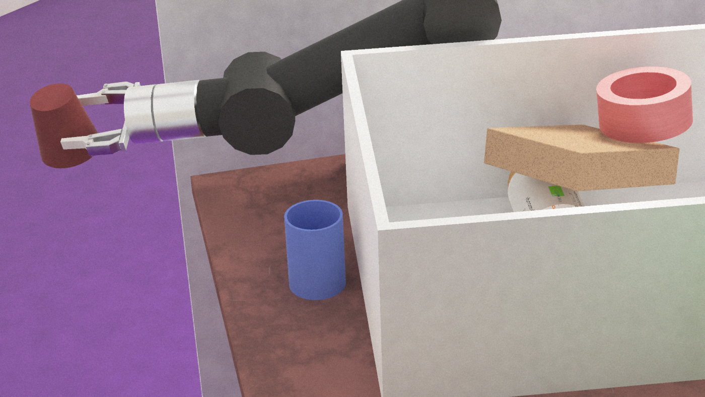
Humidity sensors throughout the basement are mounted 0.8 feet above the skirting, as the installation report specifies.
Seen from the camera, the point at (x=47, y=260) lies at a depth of 11.1 feet.
